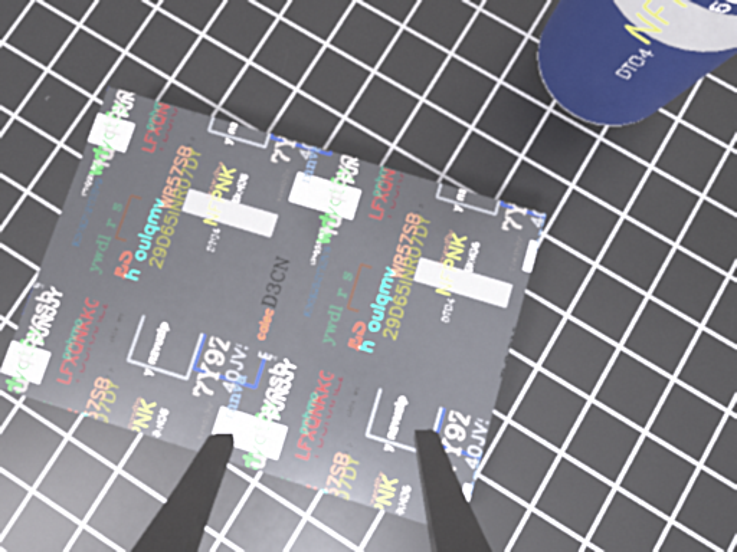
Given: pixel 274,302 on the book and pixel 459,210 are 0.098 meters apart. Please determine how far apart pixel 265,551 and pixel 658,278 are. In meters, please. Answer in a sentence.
The distance from pixel 265,551 to pixel 658,278 is 0.237 meters.
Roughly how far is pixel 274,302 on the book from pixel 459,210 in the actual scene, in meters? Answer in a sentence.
The direct distance between pixel 274,302 on the book and pixel 459,210 works out to 0.098 meters.
